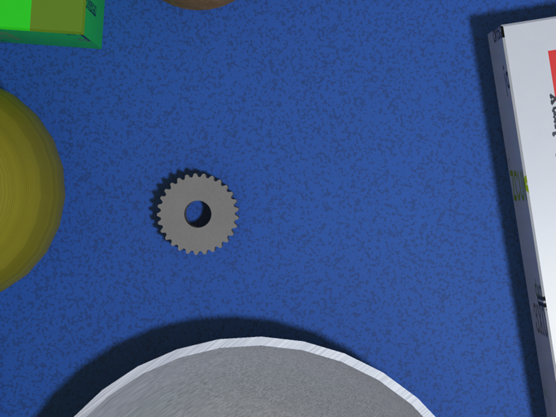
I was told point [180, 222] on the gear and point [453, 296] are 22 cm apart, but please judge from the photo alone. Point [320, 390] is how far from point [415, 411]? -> 3.8 cm
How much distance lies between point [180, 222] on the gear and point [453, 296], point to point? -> 10.5 cm
